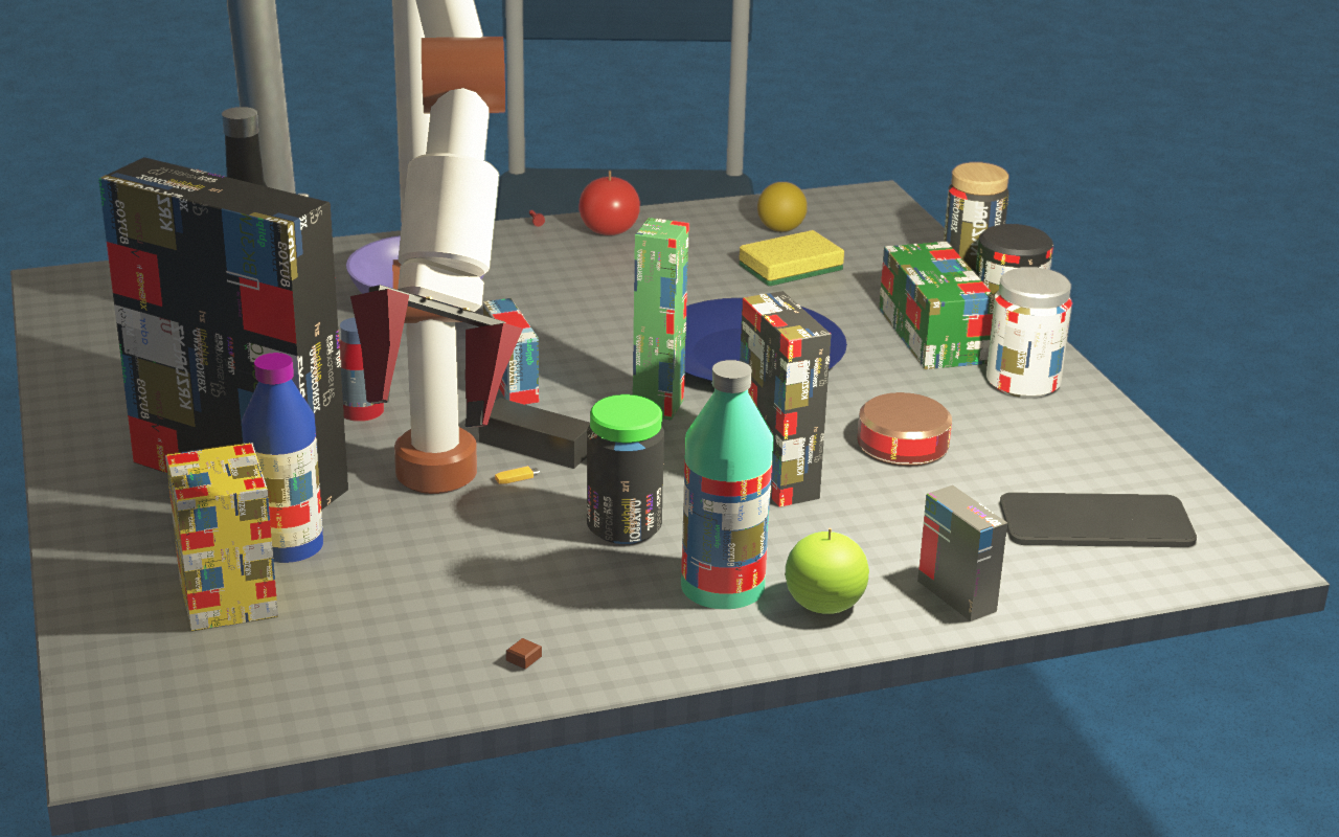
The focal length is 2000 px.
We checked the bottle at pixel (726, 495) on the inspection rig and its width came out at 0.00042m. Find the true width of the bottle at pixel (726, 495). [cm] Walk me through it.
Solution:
0.00042m can't be right, so I'll go by the picture.
Depth ≈ 157.0 cm
Endpoints: (684, 482), (770, 486)
Apparent size = √((770 − 684)² + (486 − 482)²) = 86 px
True size = depth × apparent size / focal length = 157.0 × 86 / 2000 = 6.8 cm
